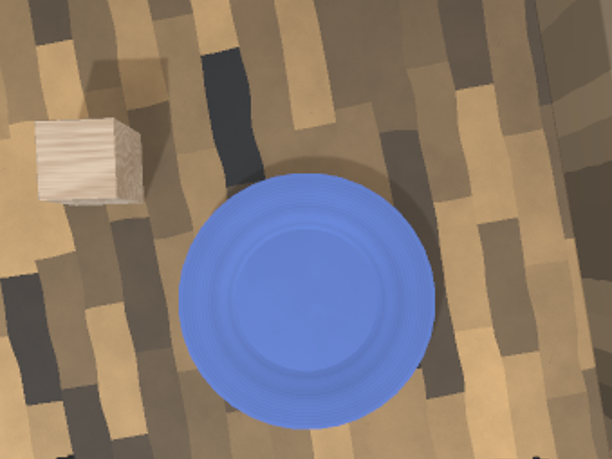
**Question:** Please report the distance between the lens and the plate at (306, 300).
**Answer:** About 38.8 centimeters

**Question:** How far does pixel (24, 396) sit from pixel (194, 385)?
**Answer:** About 14 centimeters

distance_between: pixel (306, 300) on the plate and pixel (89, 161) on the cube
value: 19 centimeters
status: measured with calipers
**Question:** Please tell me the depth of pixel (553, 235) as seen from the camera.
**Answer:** About 39.3 centimeters

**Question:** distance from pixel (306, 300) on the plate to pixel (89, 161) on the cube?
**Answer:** 19 centimeters

